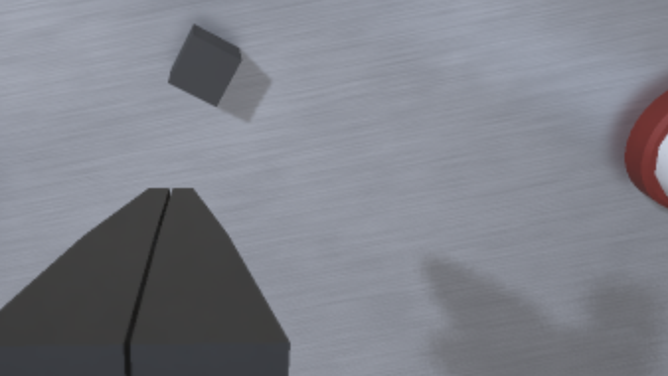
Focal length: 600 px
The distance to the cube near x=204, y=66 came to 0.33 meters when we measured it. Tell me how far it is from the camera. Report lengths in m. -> 0.33 meters, as you mentioned.
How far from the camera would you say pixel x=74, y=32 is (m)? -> It's 0.336 meters away.
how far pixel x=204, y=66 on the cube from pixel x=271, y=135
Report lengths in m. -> Straight line: 0.076 meters.
